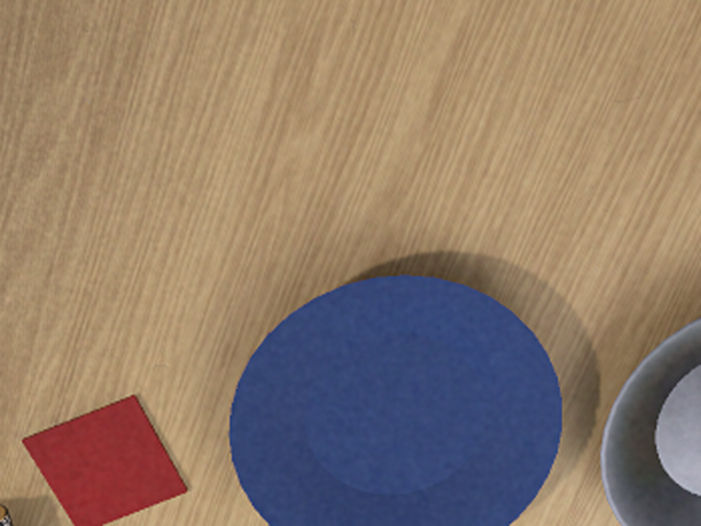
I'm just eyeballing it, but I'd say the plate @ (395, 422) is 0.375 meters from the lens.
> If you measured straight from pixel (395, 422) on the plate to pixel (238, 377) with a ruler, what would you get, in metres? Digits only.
0.081
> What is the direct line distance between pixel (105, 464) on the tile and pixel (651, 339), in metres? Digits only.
0.278
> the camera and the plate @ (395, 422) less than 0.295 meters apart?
No.
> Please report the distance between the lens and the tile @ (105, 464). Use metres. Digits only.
0.463
